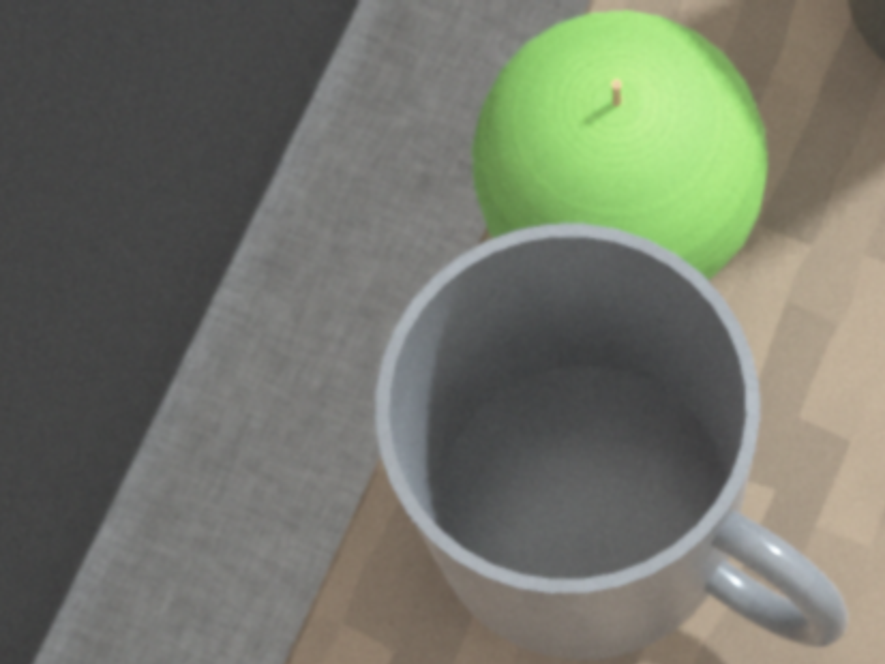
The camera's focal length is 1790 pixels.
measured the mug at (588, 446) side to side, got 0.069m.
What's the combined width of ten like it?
0.69m.
